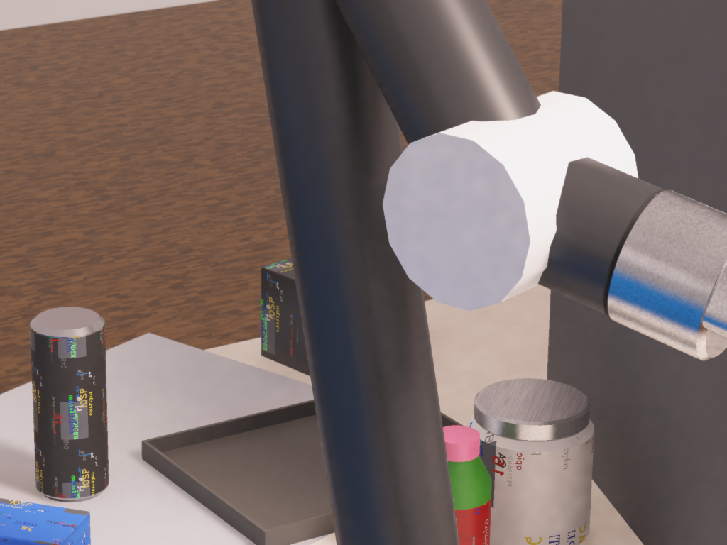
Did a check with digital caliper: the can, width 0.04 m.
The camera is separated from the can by 1.33 m.
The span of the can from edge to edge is 0.04 m.
